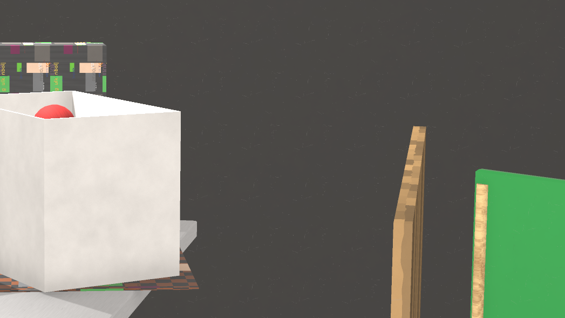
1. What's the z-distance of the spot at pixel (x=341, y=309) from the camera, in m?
4.96
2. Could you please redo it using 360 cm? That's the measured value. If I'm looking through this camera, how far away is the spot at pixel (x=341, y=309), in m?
3.6
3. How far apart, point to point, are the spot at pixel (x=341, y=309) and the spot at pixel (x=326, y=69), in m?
0.53
